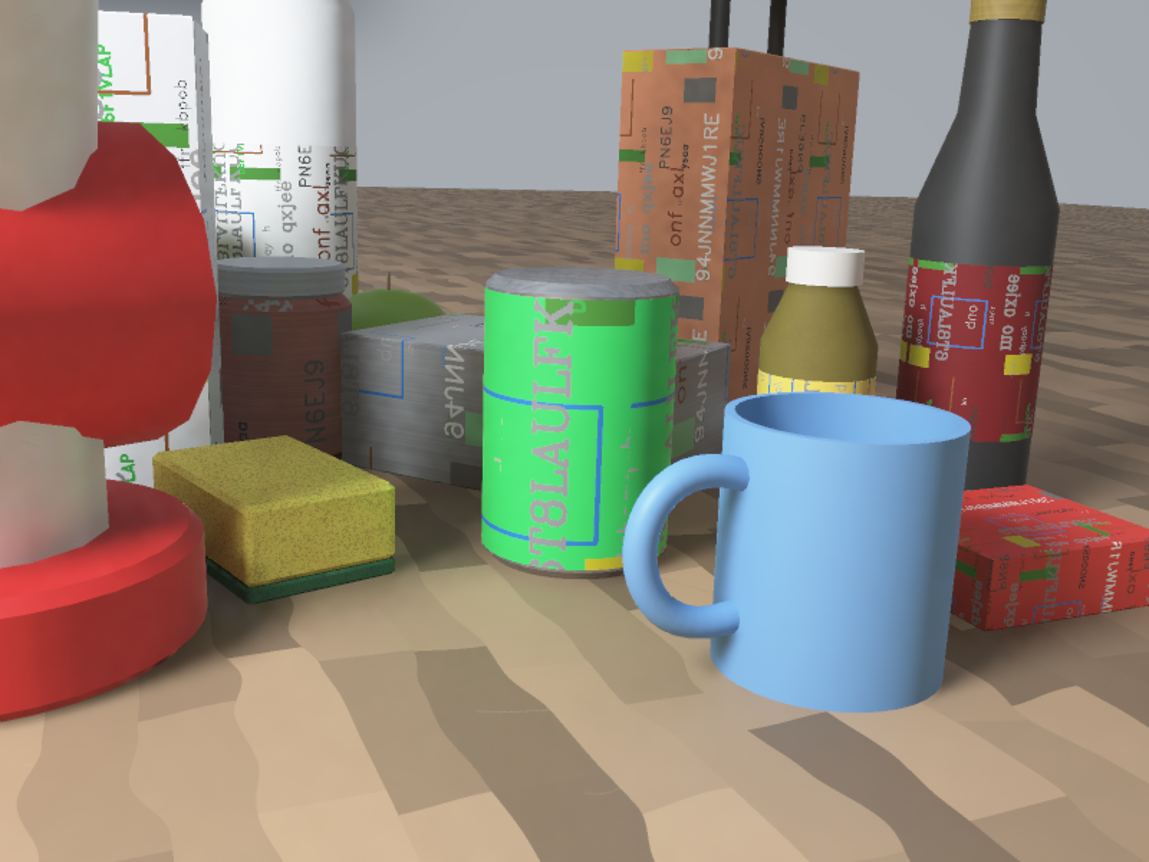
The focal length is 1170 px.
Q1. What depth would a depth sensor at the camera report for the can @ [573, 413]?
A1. 16.4 in

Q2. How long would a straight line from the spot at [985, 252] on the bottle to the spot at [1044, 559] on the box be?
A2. 5.7 in

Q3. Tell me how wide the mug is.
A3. 3.8 in

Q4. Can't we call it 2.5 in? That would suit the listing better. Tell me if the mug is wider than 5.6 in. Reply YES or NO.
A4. NO

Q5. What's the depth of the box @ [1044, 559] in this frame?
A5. 15.8 in

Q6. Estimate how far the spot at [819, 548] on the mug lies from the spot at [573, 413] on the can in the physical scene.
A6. 4.7 in

